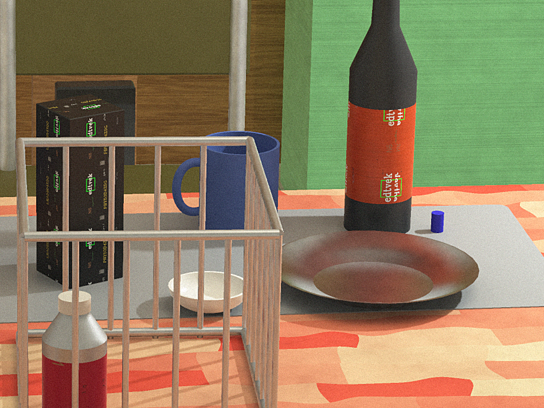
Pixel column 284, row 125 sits 5.82m from the camera.
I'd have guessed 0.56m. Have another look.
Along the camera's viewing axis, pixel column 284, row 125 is 5.82m out.
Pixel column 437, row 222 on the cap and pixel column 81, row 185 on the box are 0.45m apart.
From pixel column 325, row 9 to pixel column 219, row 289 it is 2.64m.
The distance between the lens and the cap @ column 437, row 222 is 3.05m.
